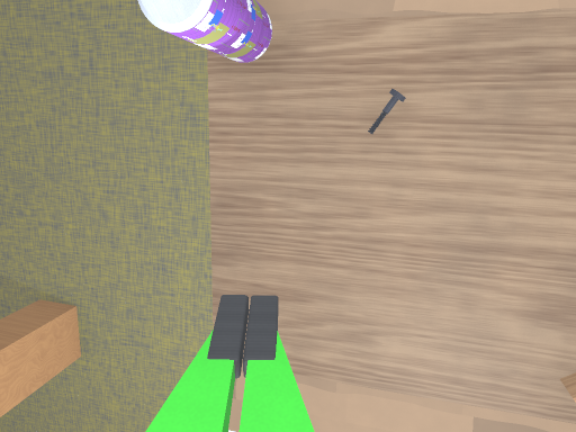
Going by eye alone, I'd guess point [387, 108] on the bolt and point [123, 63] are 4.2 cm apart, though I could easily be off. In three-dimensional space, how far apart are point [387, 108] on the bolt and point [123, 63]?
Point [387, 108] on the bolt and point [123, 63] are 112.8 cm apart.
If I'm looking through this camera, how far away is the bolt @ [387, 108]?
The distance from the camera to the bolt @ [387, 108] is 33.9 cm.
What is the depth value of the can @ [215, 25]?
Relative to the camera, the can @ [215, 25] sits at a depth of 25.8 cm.
